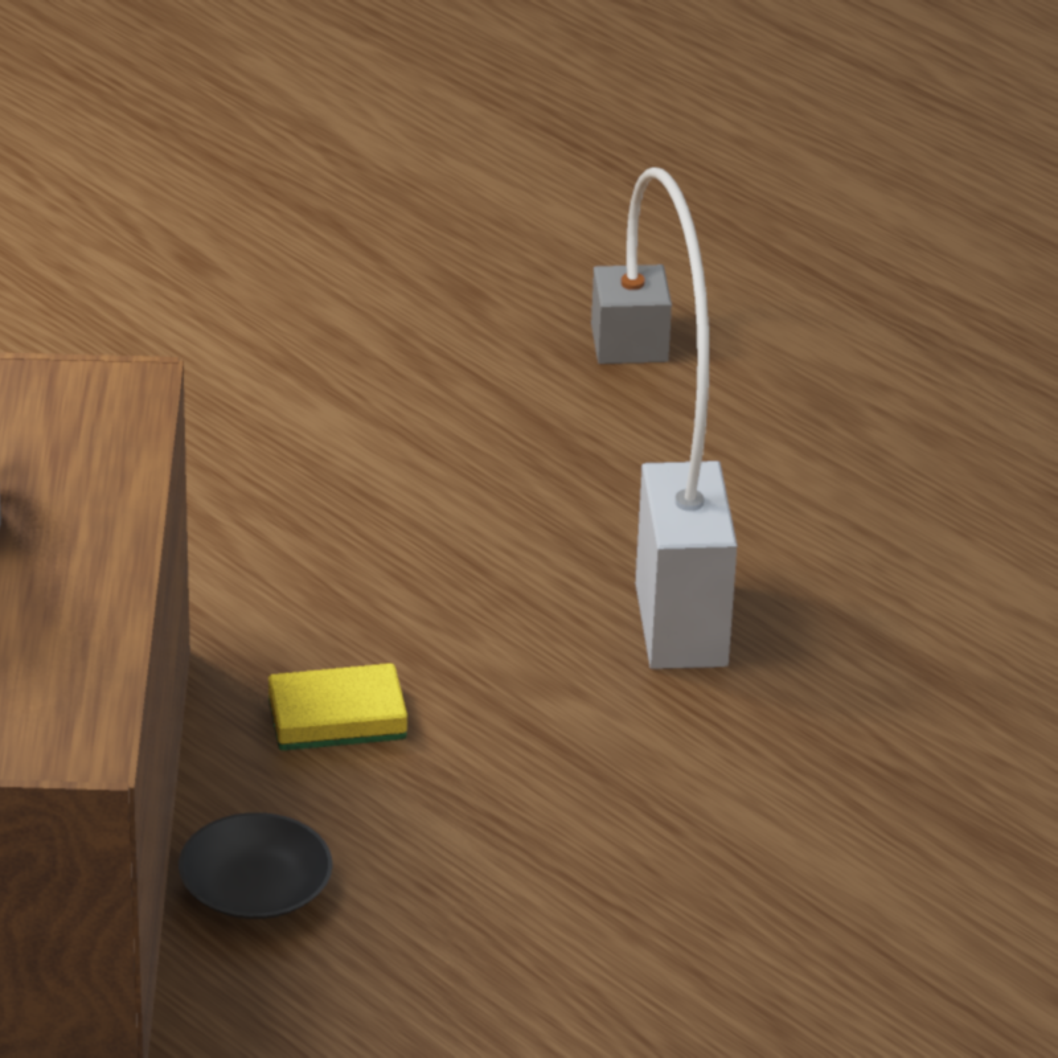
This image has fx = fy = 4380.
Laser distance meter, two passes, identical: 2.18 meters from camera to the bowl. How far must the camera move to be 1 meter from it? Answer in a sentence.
That comes to 1.18 meters.

